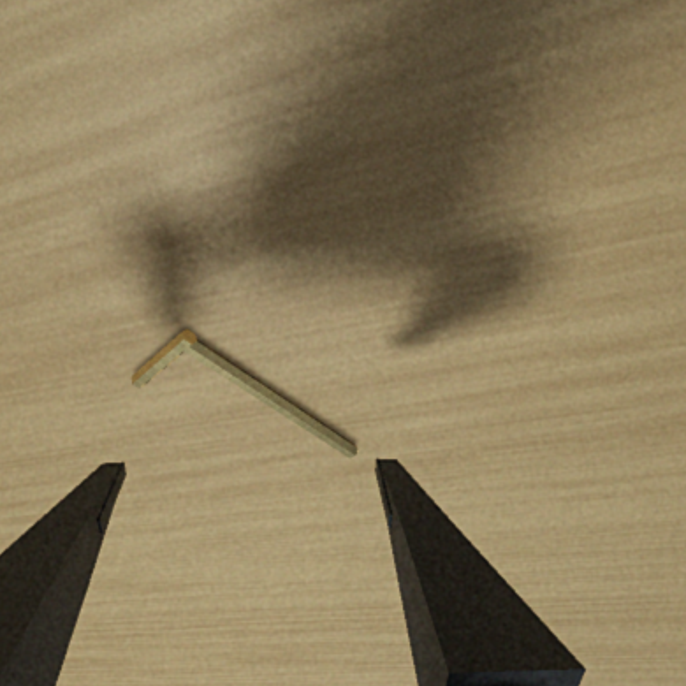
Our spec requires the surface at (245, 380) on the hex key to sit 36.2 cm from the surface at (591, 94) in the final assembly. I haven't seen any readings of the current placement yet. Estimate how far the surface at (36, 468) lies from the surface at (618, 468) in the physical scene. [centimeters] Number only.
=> 25.4
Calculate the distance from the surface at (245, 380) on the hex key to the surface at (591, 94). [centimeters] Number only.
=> 12.9
